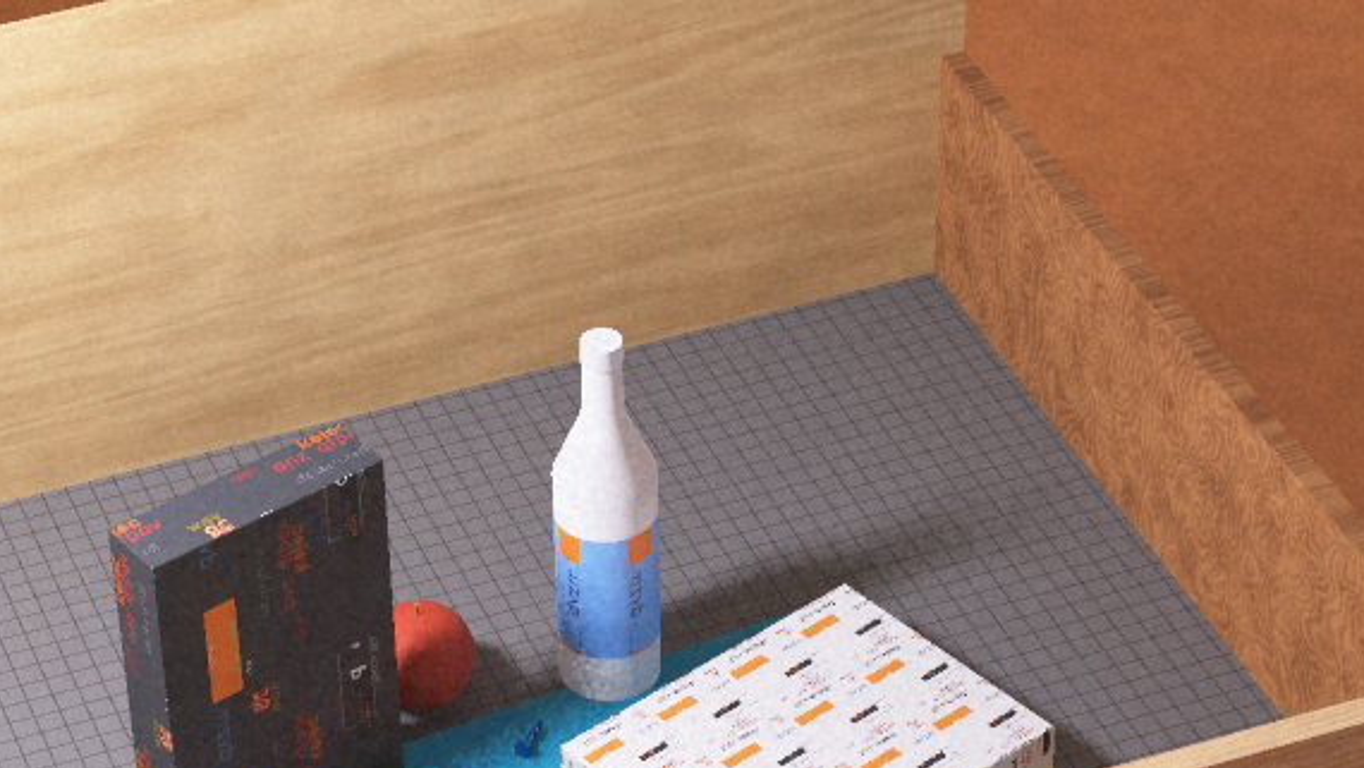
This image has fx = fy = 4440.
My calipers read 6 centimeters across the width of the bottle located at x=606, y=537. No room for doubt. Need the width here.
No need to estimate: it's 6 centimeters.
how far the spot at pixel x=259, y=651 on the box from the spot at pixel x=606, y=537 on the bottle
Straight line: 23 centimeters.
